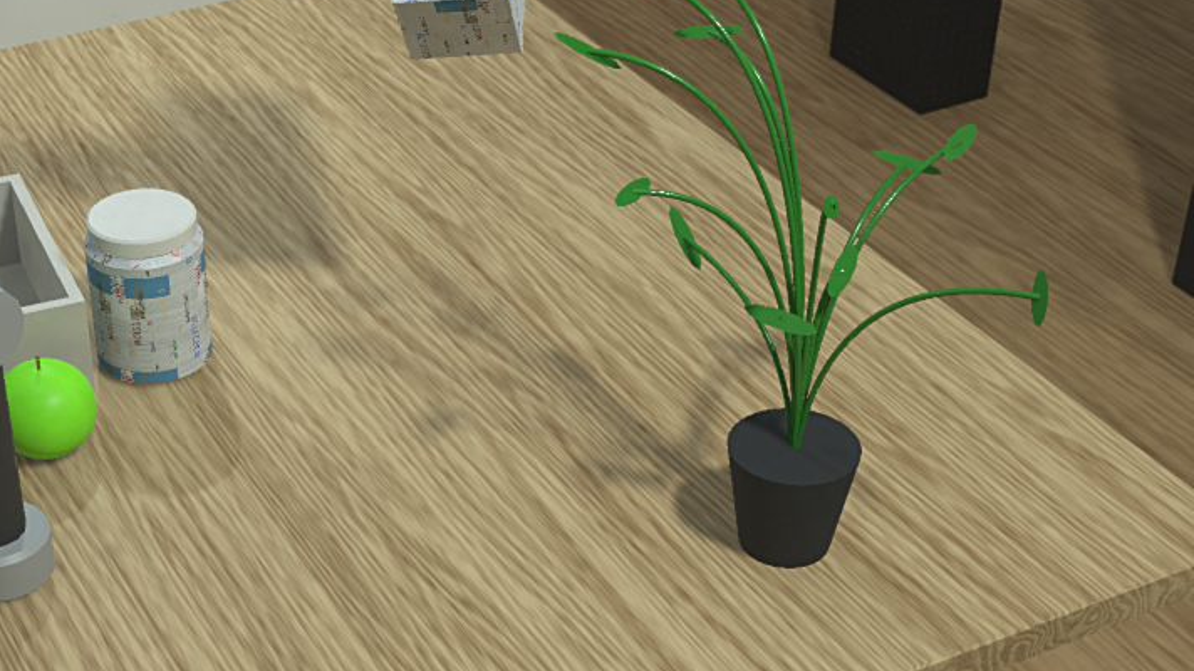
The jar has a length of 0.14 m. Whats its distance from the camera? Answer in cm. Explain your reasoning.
True size: about 14.0 cm (as stated)
Endpoints: (137, 191), (160, 382)
Size in the image = sqrt((160 - 137)^2 + (382 - 191)^2) = 192 px
Focal length: about 2160 px
Distance = focal length * true size / size in the image = 2160 * 14.0 / 192 = 157.5 cm
